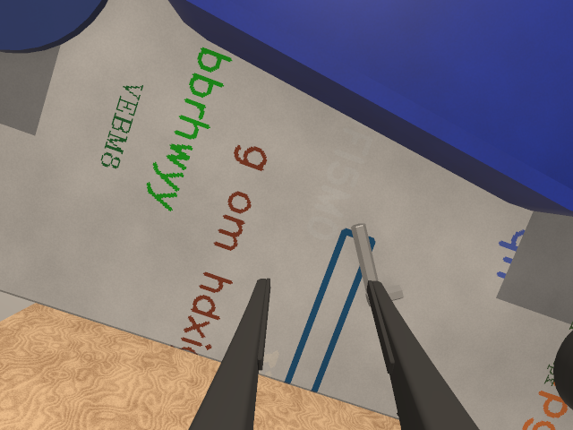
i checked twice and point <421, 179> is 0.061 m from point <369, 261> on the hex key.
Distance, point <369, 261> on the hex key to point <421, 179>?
You said it's 0.061 m.
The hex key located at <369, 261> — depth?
The depth is 0.219 m.
